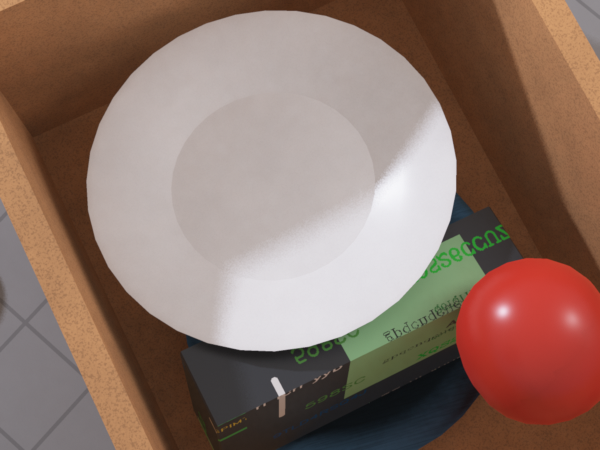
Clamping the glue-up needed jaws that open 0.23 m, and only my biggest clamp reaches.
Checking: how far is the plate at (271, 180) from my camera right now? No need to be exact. Approx. 0.55 m
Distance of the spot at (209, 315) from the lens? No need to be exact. Approx. 0.52 m
